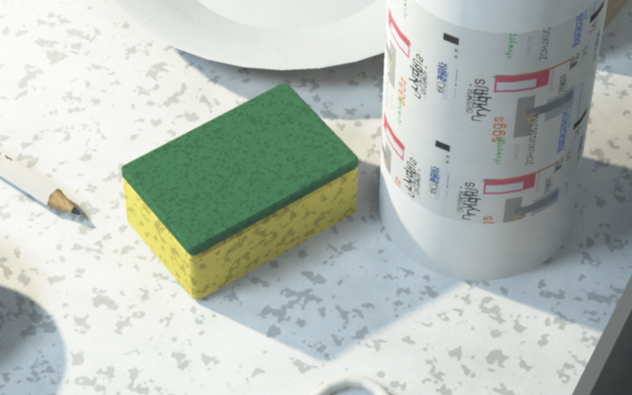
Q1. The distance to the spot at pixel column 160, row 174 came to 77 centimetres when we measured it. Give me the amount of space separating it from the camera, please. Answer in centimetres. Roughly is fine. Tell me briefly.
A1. Depth: 77 centimetres.

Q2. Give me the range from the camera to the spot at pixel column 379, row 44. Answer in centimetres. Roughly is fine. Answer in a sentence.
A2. The camera is 84 centimetres from the spot at pixel column 379, row 44.

